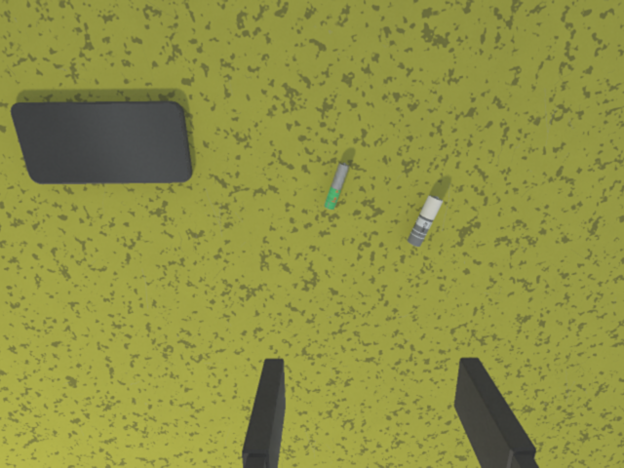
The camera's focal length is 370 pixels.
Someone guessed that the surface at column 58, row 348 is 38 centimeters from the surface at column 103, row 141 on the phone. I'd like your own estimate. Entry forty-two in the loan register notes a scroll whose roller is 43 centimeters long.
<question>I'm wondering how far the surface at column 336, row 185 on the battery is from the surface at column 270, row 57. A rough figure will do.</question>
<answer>12 centimeters</answer>
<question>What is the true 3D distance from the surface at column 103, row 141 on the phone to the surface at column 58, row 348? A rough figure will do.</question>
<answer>25 centimeters</answer>
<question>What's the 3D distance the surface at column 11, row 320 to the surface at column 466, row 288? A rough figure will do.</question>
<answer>49 centimeters</answer>
